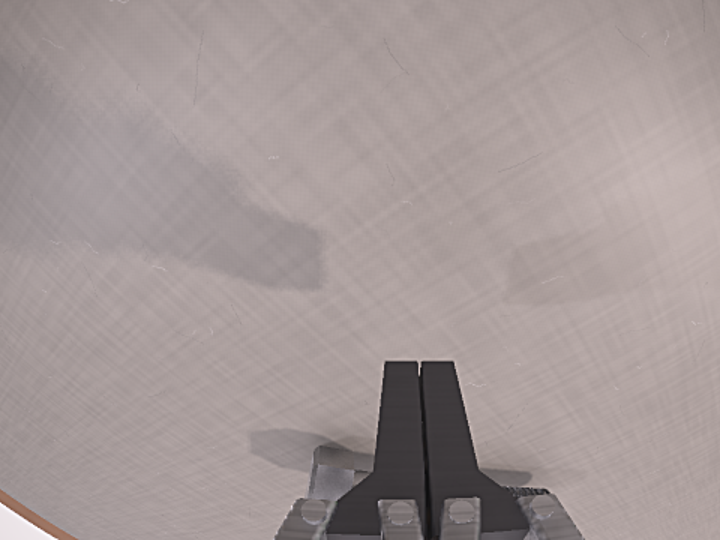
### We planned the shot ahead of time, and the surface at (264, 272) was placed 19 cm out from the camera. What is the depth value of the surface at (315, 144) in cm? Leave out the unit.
15.7

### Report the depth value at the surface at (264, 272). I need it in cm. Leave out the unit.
19

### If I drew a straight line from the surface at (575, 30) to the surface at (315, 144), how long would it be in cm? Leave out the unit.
10

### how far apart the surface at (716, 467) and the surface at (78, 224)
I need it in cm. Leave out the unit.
49

